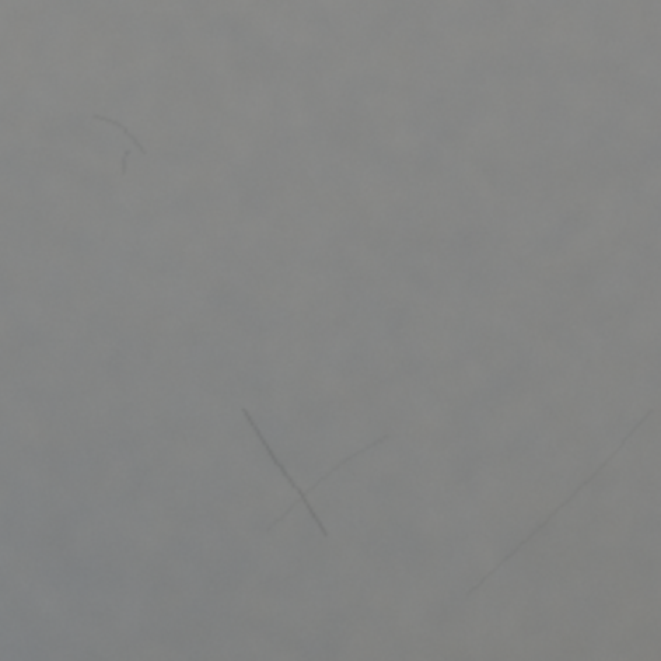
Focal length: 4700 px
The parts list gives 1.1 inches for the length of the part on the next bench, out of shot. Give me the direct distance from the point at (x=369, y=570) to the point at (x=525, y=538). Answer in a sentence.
Measured in 3D, the distance from the point at (x=369, y=570) to the point at (x=525, y=538) is 0.8 inches.
